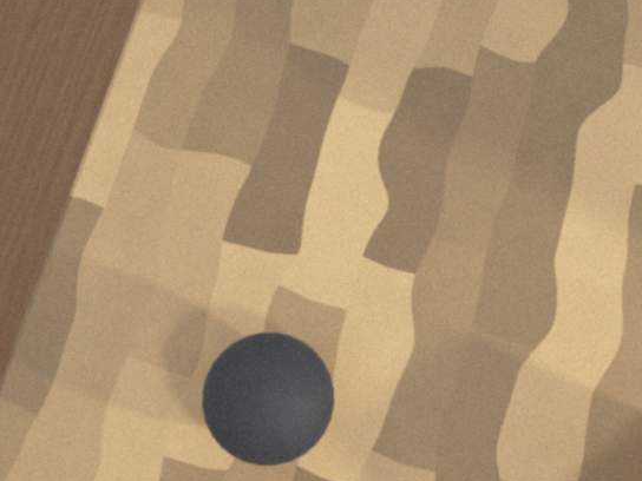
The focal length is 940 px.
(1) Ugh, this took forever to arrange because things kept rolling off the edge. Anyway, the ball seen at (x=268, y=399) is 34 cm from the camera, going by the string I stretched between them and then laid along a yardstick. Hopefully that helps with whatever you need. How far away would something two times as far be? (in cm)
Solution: 68 cm
